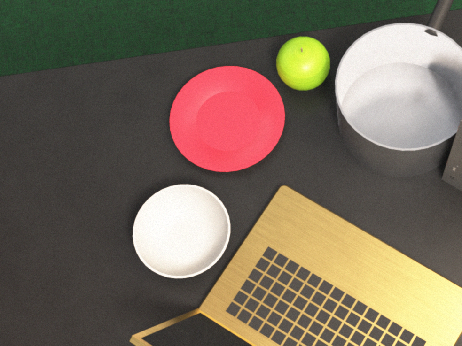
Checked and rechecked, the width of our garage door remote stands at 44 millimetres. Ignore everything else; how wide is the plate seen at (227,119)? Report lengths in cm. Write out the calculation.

Depth ≈ 126.6 cm
Endpoints: (169, 119), (284, 119)
Apparent size = 284 - 169 = 115 px
Focal length ≈ 830 px
Actual size = depth × apparent size / focal length = 126.6 × 115 / 830 = 17.5 cm
